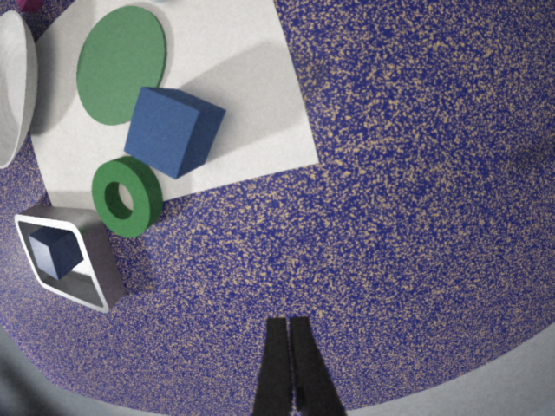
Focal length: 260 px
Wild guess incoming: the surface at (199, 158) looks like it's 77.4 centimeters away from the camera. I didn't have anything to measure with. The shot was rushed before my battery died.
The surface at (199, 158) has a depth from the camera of 16 centimeters.
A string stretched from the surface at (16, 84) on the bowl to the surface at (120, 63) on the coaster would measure 19.5 centimeters.
